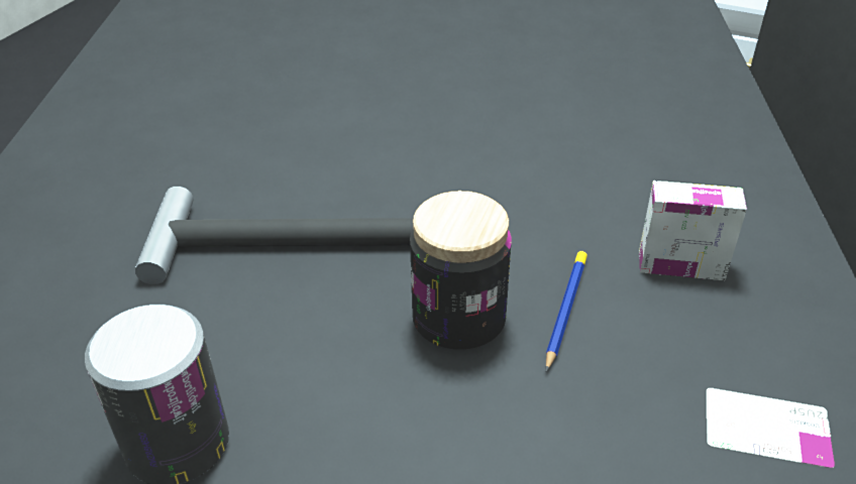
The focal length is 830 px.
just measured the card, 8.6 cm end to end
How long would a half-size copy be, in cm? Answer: 4.3 cm
